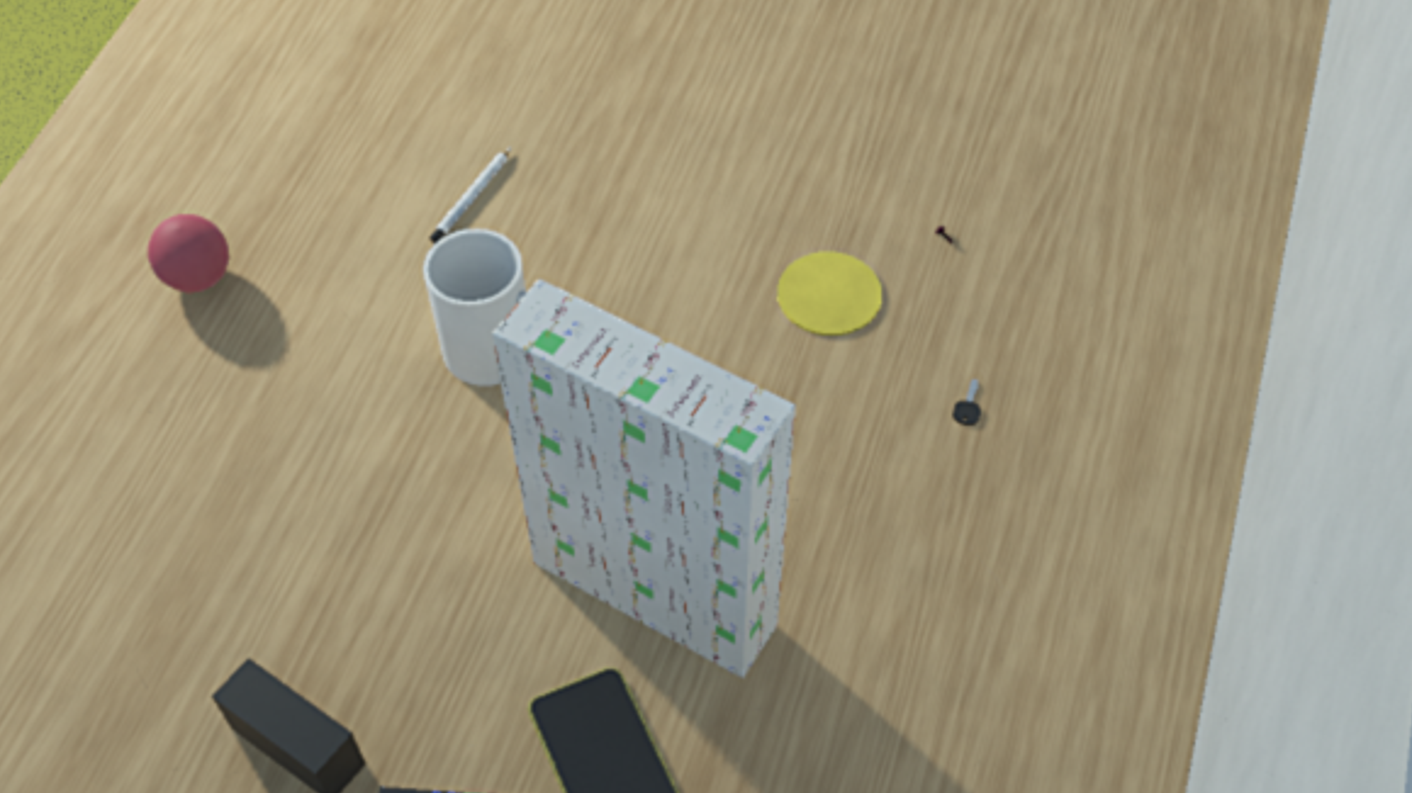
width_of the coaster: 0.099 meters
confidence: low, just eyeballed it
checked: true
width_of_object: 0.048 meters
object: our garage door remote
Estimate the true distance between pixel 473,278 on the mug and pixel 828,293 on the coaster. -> ~0.304 meters
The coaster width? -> The coaster: about 0.088 meters.
